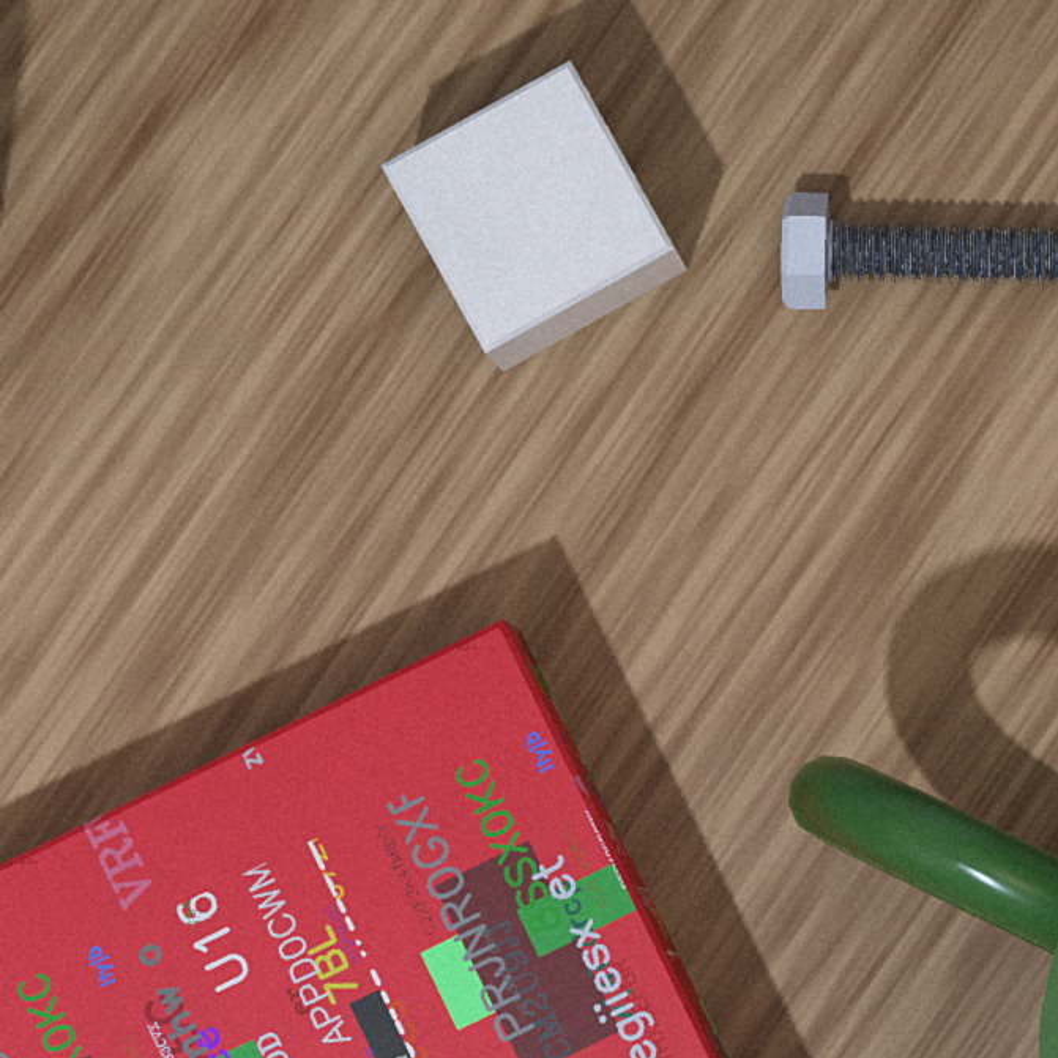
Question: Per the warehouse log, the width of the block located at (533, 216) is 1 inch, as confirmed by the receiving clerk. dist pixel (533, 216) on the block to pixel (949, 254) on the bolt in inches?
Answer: 2

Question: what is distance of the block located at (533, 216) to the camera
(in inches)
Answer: 34.8

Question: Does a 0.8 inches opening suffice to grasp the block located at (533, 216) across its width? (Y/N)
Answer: N.

